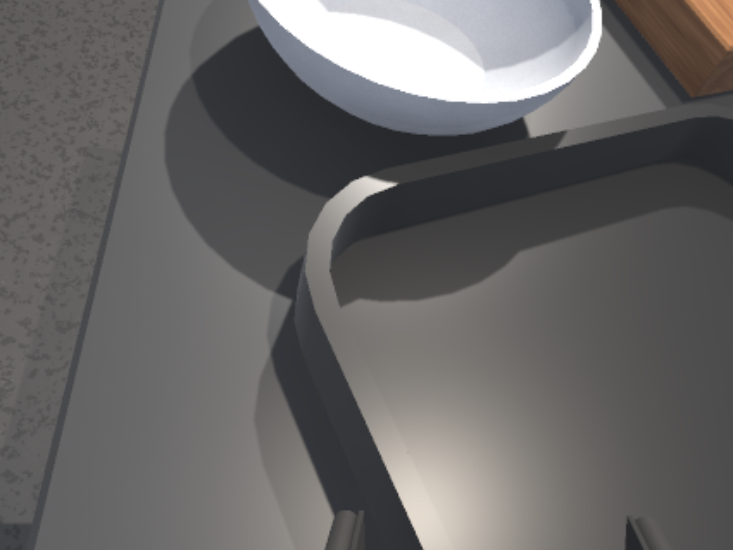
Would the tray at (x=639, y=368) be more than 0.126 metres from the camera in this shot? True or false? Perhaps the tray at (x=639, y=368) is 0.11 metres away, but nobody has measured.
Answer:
true
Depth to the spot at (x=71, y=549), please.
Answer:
0.141 metres
